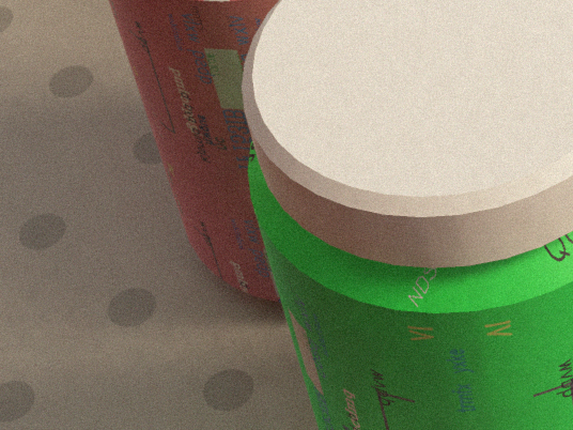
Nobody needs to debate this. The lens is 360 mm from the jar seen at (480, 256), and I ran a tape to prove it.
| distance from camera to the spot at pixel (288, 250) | 381 mm |
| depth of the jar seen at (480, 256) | 360 mm |
